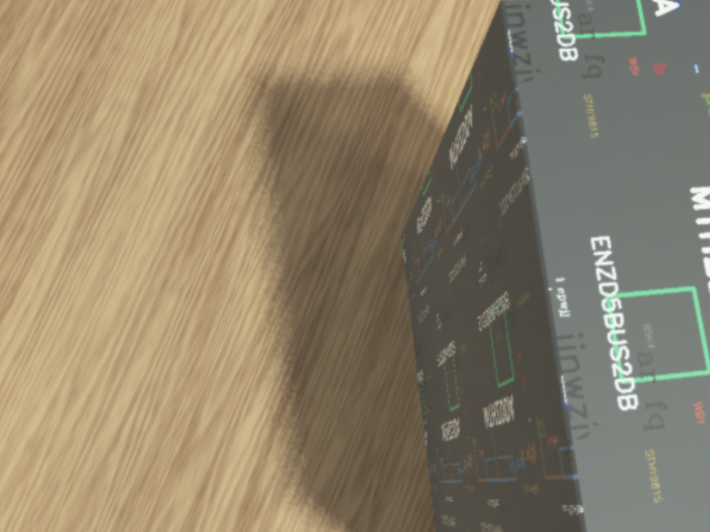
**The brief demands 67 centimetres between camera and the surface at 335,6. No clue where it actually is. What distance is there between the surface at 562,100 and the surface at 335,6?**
Approx. 26.3 centimetres

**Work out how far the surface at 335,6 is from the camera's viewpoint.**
Approx. 45.1 centimetres

